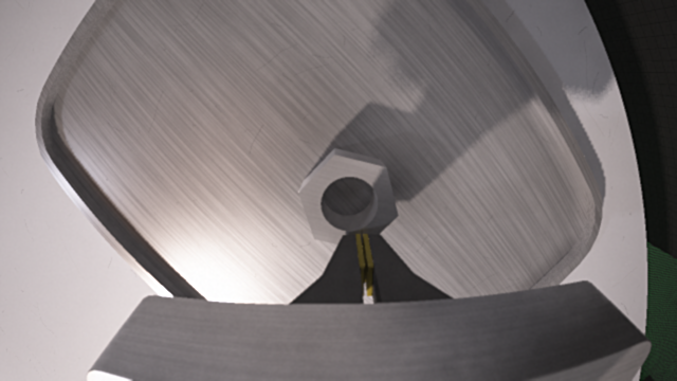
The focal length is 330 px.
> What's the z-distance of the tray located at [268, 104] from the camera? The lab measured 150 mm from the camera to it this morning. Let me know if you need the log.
150 mm
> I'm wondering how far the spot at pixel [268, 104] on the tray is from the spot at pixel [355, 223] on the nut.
approximately 70 mm
